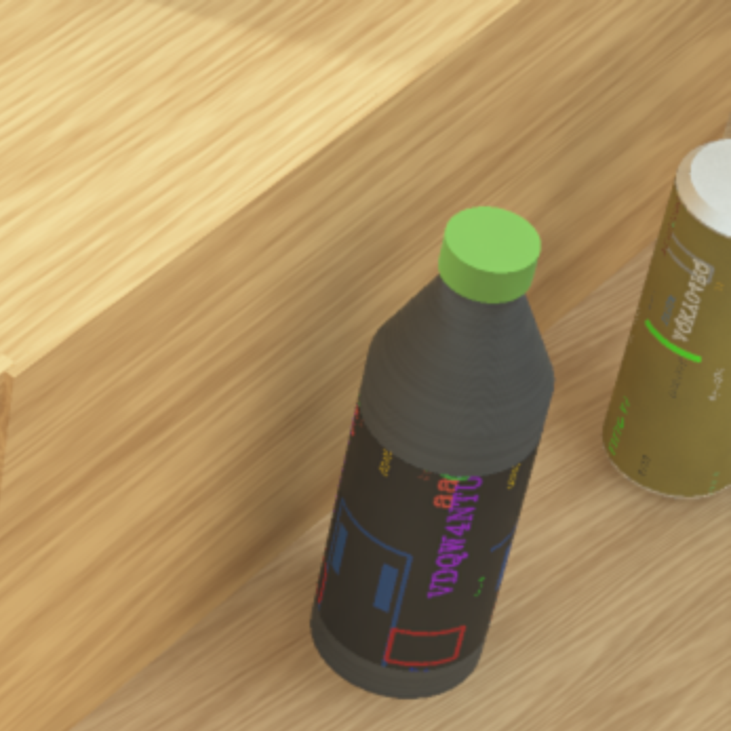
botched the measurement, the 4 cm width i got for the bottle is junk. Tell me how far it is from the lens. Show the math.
True size ≈ 5.9 cm
Edge pixels: (353, 429), (530, 476)
Size in the image = √((530 - 353)² + (476 - 429)²) = 183 px
Focal length ≈ 3590 px
Depth = focal length × true size / size in the image = 3590 × 5.9 / 183 = 115.7 cm
